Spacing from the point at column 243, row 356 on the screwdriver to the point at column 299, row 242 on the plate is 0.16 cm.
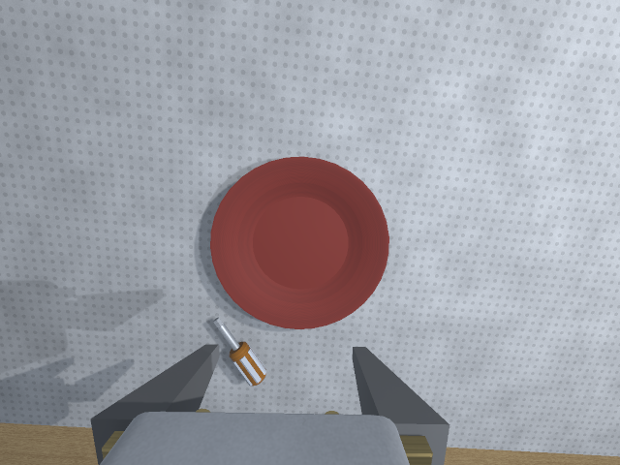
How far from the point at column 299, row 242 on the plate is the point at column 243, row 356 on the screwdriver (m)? That 0.16 cm doesn't fit this picture. I'd estimate 0.16 m.
